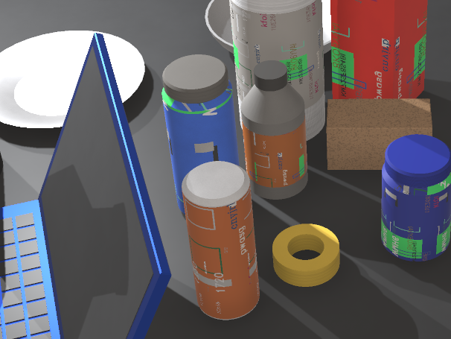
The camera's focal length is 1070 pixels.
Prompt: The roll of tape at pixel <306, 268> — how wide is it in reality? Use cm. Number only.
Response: 5.7

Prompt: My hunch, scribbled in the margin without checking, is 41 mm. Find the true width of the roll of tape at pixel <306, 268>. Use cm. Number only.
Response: 5.7

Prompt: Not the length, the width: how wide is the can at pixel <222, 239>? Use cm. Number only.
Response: 5.1

